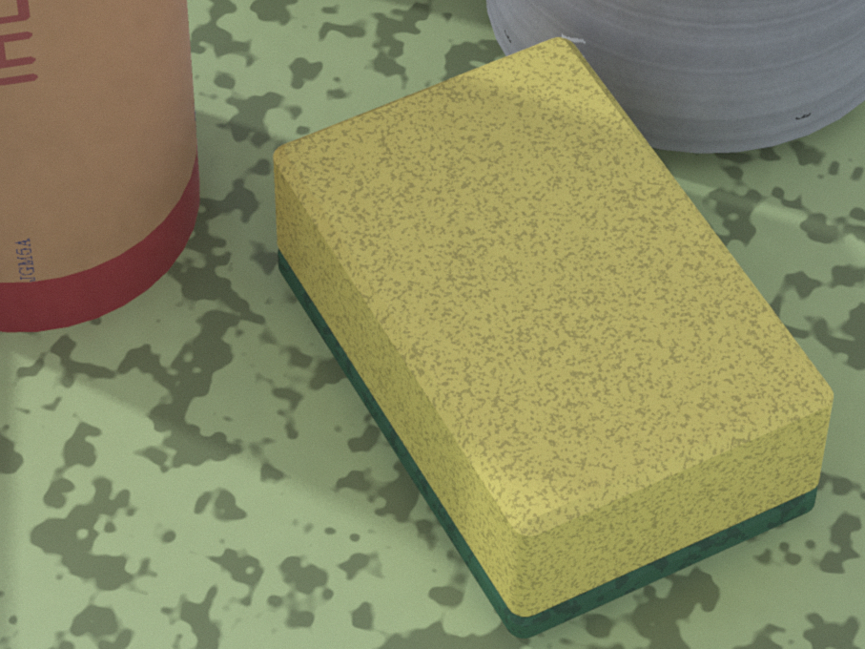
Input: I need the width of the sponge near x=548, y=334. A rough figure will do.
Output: roughly 7 cm
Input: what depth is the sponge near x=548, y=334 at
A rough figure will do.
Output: roughly 56 cm
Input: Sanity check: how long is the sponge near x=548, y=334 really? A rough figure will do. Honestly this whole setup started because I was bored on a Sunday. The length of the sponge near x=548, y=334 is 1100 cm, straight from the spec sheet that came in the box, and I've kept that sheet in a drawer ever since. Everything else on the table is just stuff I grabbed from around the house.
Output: I think there's been a mix-up: it looks like 10 cm, not 1100 cm.
